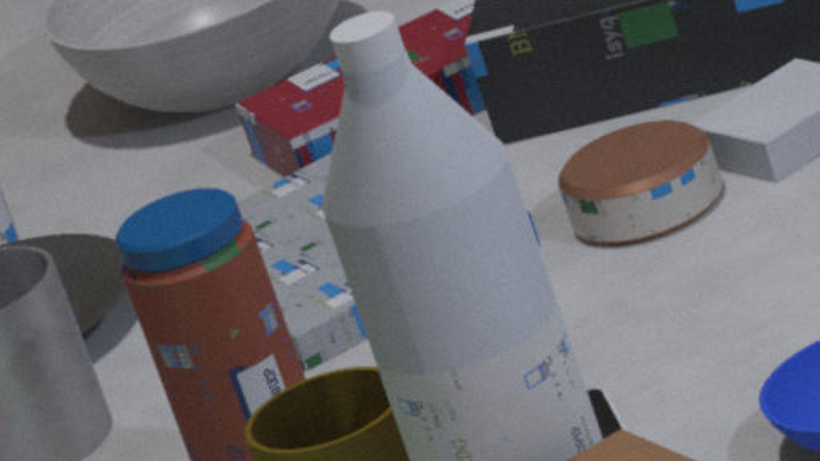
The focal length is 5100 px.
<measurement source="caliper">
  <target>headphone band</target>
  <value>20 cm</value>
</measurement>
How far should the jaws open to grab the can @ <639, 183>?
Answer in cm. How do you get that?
Depth ~ 274.7 cm
Endpoints: (565, 207), (713, 158)
Apparent size = sqrt((713 - 565)**2 + (207 - 158)**2) = 156 px
Physical size = depth * apparent size / focal length = 274.7 * 156 / 5100 = 8.4 cm
